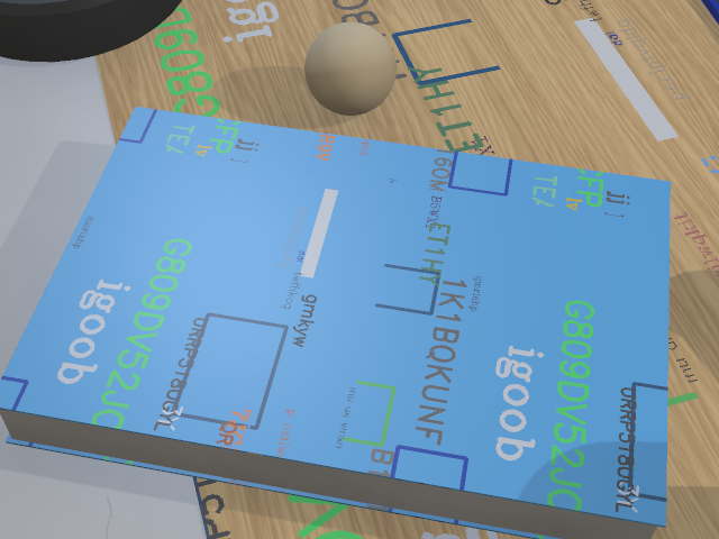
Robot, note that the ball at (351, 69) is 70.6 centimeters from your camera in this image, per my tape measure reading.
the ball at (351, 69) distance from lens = 70.6 centimeters
